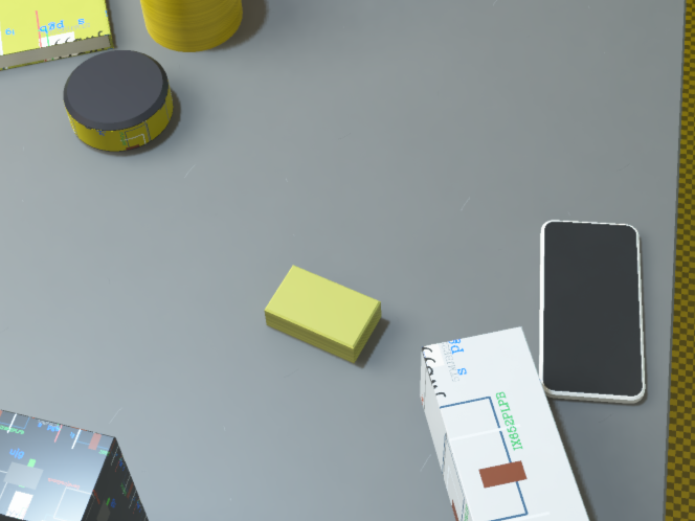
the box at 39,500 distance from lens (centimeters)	69.8
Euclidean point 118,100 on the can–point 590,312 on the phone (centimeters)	39.9
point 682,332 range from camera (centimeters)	172.3
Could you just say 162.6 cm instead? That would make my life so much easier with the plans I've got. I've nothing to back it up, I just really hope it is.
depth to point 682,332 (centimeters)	172.3
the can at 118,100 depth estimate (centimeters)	101.7
